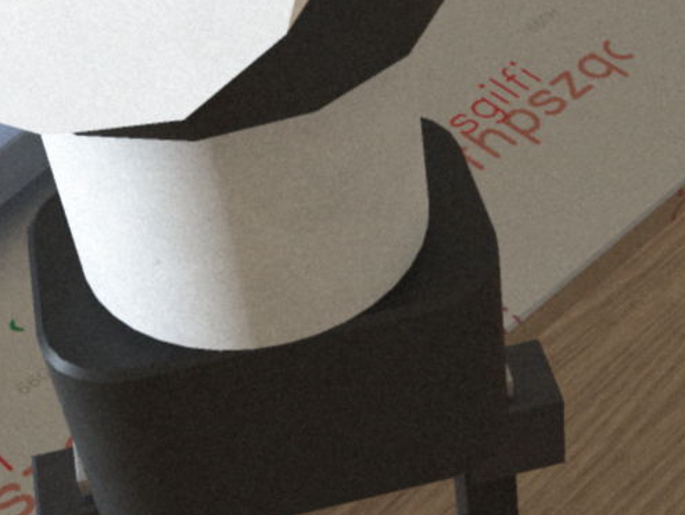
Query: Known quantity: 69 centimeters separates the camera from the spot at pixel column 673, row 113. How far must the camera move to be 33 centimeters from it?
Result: 36 centimeters
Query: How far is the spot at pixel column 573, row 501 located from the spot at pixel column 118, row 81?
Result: 118 centimeters
